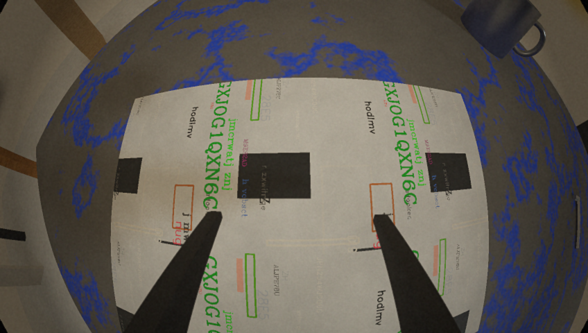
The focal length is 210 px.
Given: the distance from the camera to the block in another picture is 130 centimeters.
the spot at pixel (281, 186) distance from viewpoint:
11.9 centimeters.
